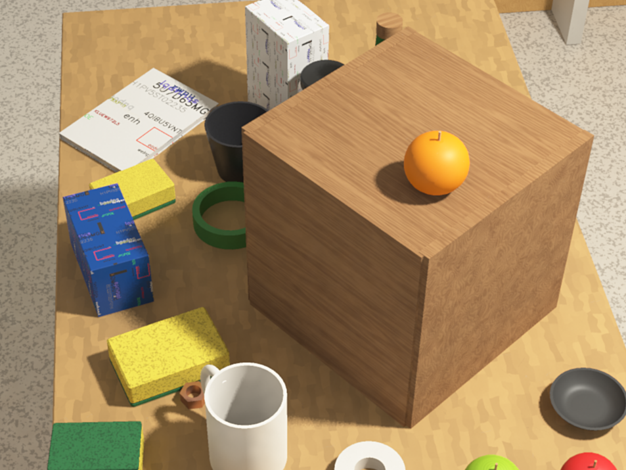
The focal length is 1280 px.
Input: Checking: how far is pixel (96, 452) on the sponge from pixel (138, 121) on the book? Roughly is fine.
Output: It comes to 21in.
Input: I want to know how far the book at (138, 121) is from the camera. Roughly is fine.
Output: Roughly 66in.
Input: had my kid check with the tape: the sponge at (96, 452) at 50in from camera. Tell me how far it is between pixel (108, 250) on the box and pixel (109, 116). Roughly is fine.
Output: It comes to 13in.
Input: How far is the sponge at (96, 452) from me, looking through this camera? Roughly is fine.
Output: Based on your figure, 50in.
